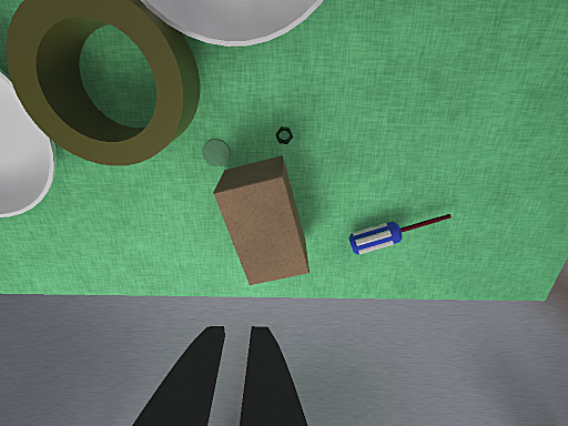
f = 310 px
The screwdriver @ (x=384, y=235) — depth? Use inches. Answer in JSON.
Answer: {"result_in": 11.4}
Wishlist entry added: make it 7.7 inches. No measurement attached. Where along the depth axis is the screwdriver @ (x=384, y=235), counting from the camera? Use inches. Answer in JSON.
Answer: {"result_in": 11.4}
